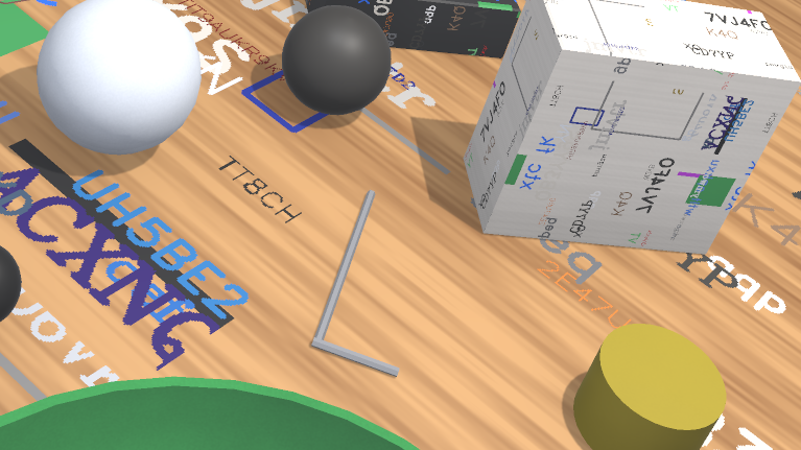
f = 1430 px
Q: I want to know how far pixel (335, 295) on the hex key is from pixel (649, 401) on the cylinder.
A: 109 millimetres.
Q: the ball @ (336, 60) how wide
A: 41 millimetres.
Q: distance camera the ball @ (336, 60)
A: 535 millimetres.
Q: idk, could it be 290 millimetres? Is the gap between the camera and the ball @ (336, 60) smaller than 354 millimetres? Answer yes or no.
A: No.
